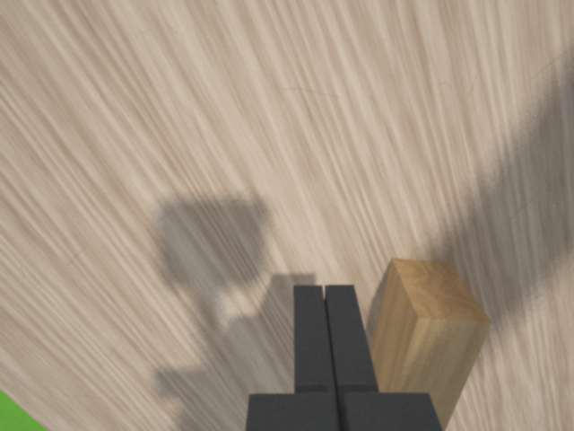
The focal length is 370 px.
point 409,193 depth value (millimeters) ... 170
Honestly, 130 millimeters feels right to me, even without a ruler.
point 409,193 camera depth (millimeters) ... 170
